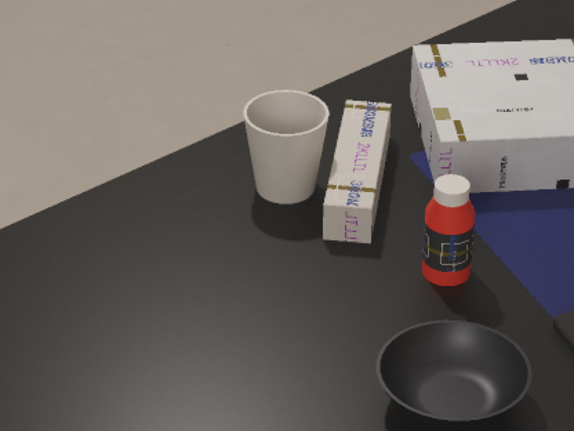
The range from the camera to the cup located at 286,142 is 168 cm.
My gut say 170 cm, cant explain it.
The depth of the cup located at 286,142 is 168 cm.
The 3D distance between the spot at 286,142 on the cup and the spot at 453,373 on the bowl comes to 28 cm.
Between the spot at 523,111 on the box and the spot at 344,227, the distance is 22 cm.
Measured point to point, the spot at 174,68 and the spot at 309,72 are 26 cm apart.
